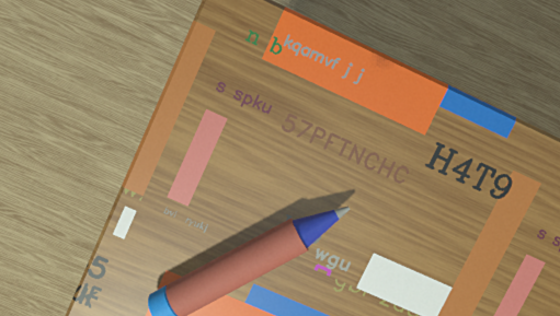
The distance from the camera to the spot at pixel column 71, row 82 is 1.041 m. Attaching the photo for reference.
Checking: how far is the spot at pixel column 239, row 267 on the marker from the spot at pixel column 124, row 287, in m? 0.056 m
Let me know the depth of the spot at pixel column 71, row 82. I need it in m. 1.041 m
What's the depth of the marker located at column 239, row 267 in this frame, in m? 0.23 m
